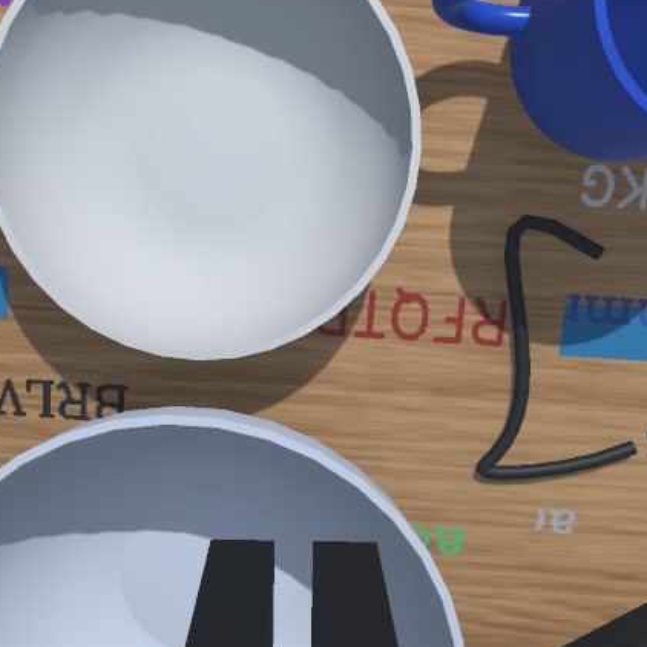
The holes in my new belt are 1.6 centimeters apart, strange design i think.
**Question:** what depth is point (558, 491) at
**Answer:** ~30.6 centimeters

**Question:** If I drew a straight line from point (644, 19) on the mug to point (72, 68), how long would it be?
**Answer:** ~20.8 centimeters

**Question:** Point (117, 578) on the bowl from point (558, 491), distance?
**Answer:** ~18.8 centimeters

